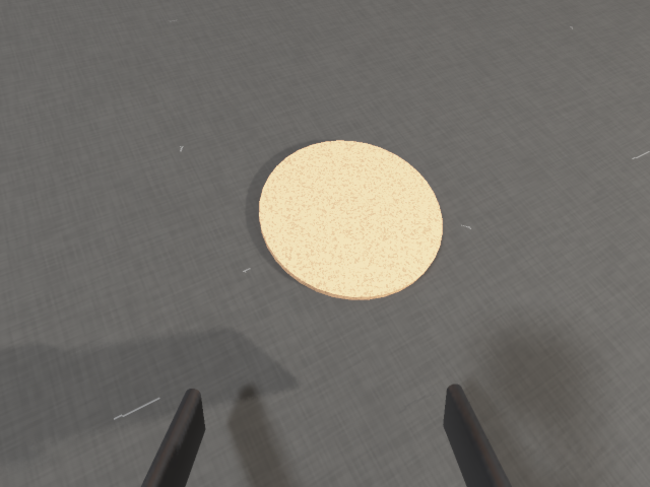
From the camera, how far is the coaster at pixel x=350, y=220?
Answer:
217 millimetres.
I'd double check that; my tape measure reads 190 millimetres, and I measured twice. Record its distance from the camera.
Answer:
190 millimetres.
